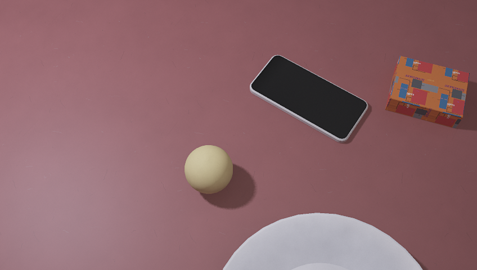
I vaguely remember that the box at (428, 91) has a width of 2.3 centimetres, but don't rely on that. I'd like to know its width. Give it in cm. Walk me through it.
Depth ≈ 69.0 cm
Edges: (391, 83), (464, 101)
Size in pixels = √((464 − 391)² + (101 − 83)²) = 75 px
Focal length ≈ 550 px
Physical size = depth × size in pixels ÷ focal length = 69.0 × 75 ÷ 550 = 9.4 cm
